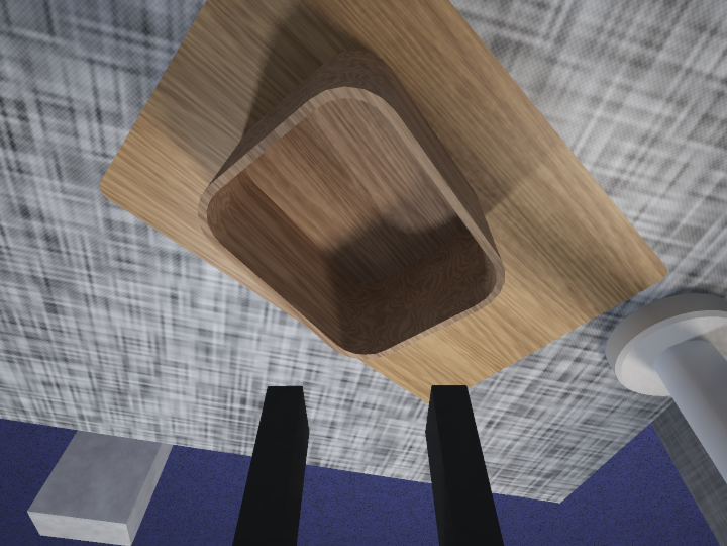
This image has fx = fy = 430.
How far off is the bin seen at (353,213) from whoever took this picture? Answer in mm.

Estimated at 261 mm.

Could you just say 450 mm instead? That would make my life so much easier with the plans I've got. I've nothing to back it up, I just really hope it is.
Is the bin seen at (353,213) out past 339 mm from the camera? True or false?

False

